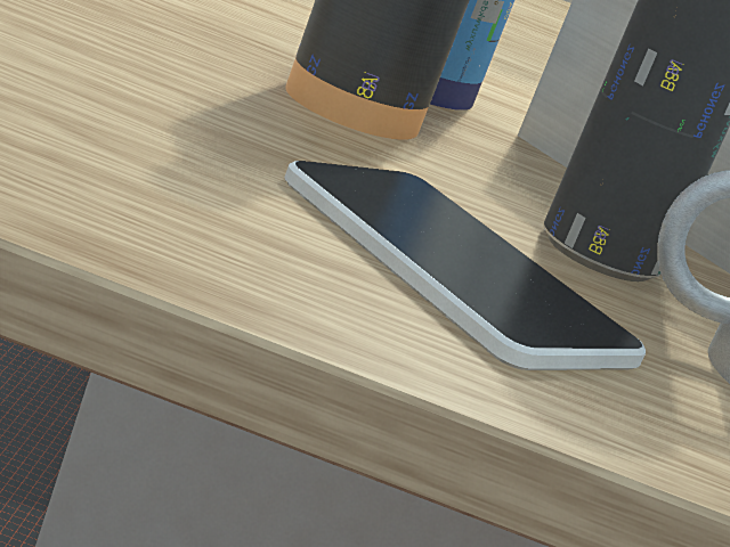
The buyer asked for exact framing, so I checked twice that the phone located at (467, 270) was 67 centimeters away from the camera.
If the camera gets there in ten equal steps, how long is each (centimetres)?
6.7 cm
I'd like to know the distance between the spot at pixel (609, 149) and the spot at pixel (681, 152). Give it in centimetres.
about 3.5 cm
